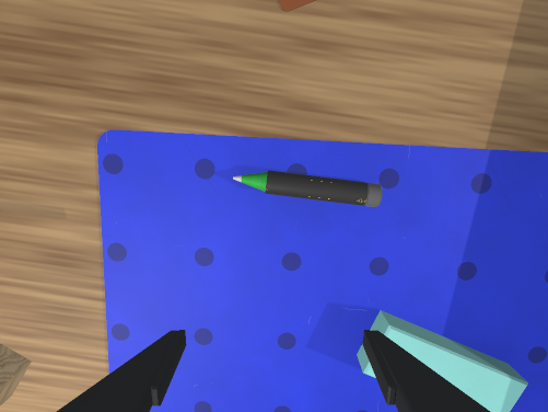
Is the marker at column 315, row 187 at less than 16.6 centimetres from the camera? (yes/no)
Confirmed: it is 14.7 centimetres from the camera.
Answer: yes
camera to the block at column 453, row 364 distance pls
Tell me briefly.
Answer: That's 15.5 centimetres.
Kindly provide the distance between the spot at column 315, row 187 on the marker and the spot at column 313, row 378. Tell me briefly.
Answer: It comes to 11.3 centimetres.
